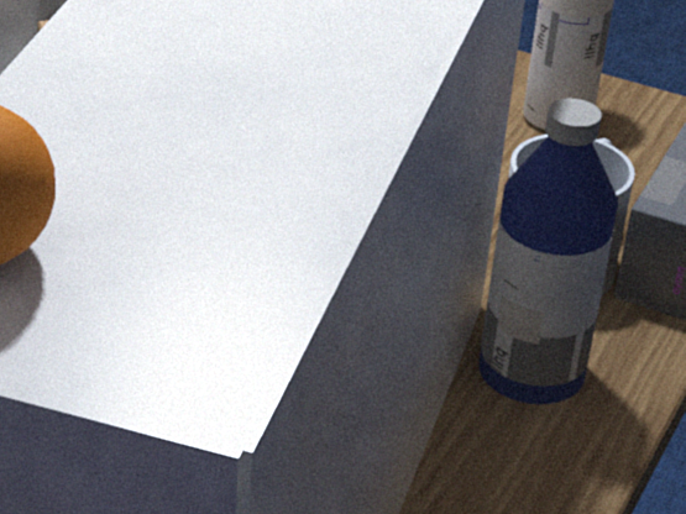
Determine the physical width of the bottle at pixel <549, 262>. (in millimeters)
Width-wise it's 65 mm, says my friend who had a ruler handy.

65 mm.

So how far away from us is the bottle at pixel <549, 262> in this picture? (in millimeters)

1059 mm.

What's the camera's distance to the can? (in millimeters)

1315 mm.

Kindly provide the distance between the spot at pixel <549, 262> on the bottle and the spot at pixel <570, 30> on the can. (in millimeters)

312 mm.

